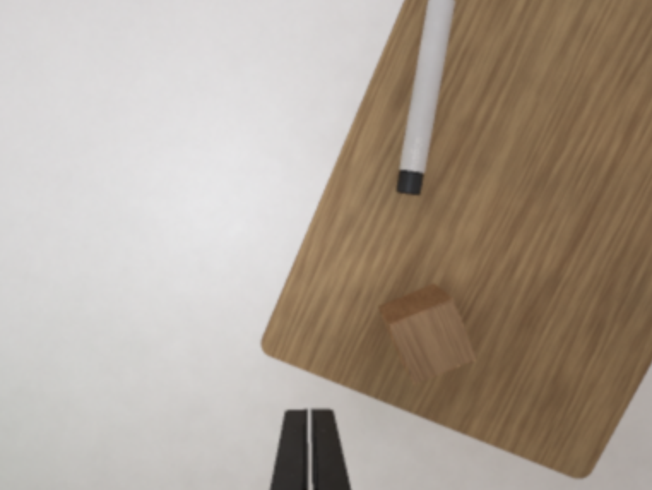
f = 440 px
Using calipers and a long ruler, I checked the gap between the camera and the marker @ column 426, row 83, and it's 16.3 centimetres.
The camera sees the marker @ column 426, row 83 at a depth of 16.3 centimetres.
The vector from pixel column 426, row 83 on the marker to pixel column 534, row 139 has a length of 5 centimetres.
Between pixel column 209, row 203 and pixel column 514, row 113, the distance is 12.4 centimetres.
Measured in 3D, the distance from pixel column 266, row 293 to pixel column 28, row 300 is 9.8 centimetres.
